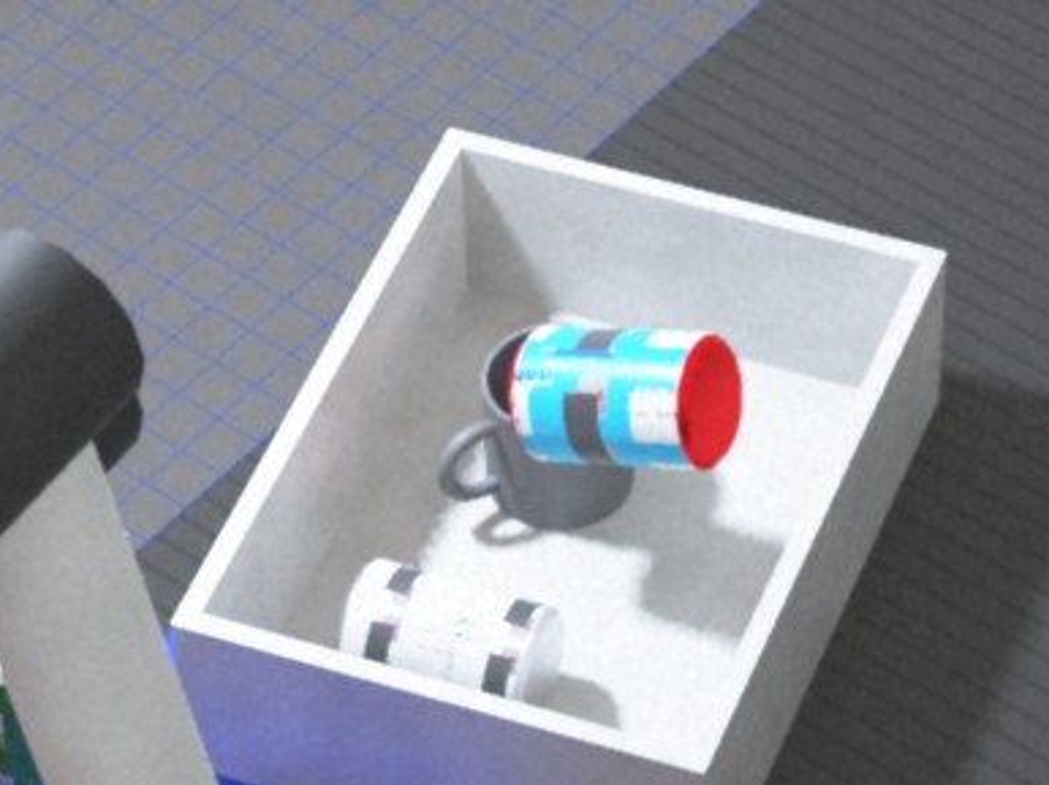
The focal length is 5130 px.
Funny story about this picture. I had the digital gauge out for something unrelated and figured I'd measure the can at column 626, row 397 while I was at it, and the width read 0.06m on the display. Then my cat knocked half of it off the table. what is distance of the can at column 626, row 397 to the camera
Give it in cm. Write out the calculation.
True size ~ 6.0 cm (as stated)
Opposite edges: (622, 463), (629, 330)
Size in pixels = sqrt((629 - 622)**2 + (463 - 330)**2) = 133 px
Distance from the camera = focal length * true size / size in pixels = 5130 * 6.0 / 133 = 231.4 cm
